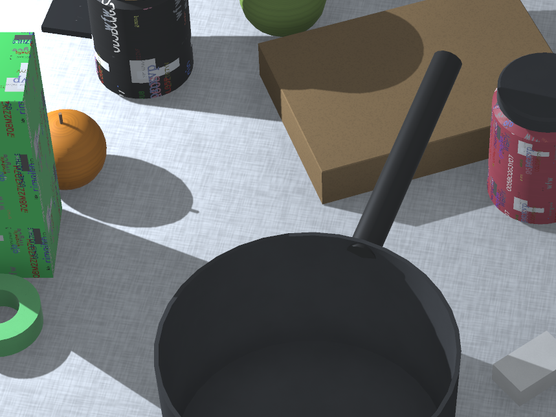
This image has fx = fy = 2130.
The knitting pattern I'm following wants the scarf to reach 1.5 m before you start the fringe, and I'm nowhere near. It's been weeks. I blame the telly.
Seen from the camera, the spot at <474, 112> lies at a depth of 1.63 m.
